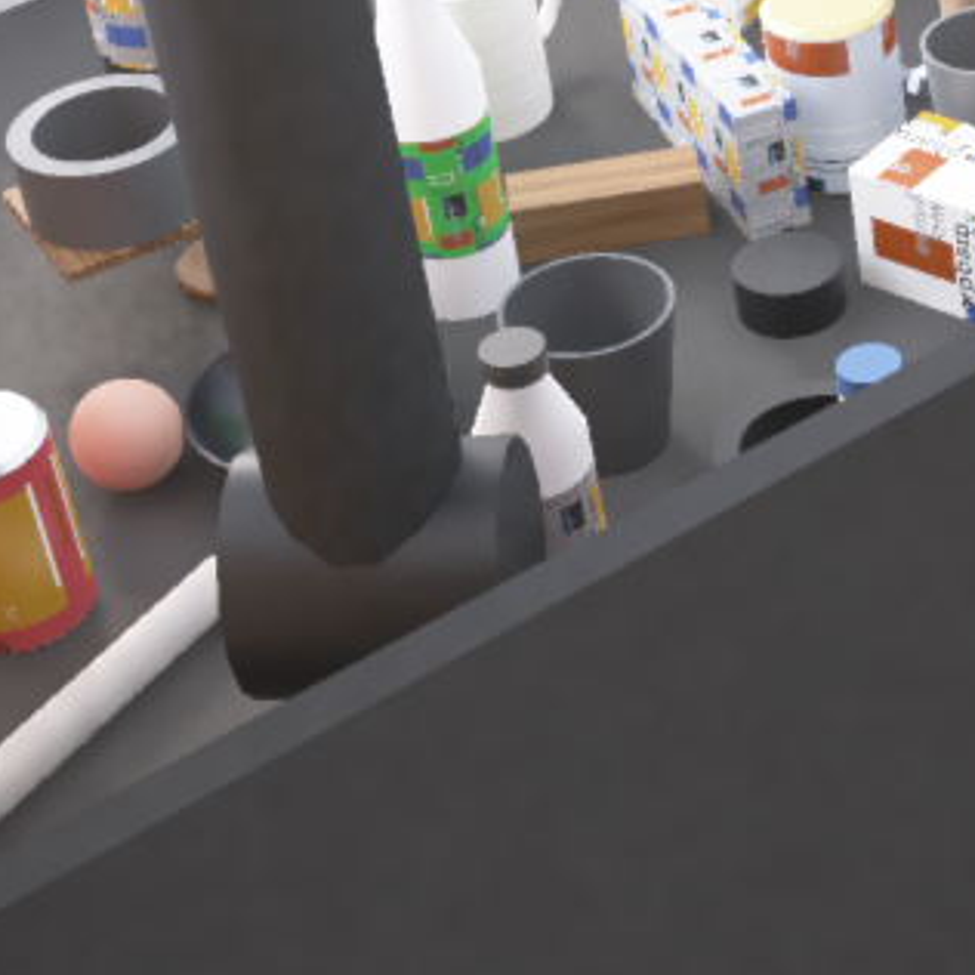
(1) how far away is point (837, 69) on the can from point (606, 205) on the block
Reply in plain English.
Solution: The distance is about 0.15 m.
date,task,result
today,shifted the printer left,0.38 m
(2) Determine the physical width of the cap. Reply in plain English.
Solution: Probably around 0.06 m.
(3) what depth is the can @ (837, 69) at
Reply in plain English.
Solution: The can @ (837, 69) sits about 1.76 m away.
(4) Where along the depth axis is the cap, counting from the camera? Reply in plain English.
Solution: It's about 1.69 m away.
